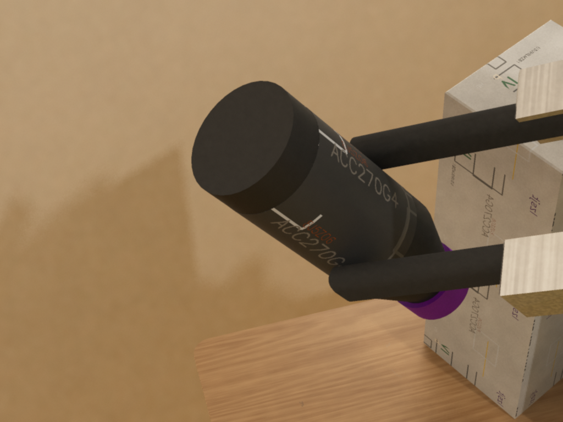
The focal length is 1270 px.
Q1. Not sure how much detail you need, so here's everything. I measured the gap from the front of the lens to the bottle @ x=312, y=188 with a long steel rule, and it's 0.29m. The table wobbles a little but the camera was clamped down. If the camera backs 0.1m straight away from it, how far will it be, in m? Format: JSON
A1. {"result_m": 0.39}

